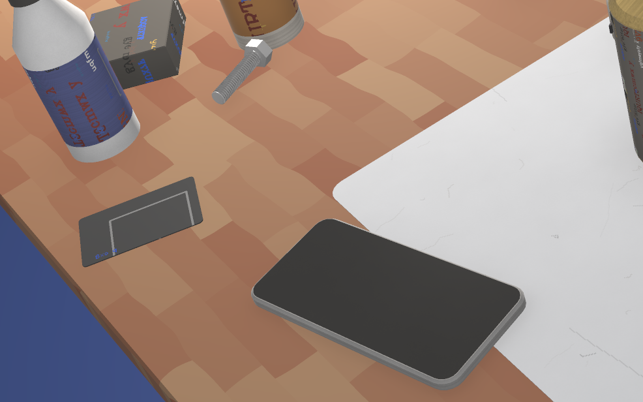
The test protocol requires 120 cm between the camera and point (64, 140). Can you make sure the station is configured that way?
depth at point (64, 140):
92 cm
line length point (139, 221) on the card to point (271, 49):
18 cm
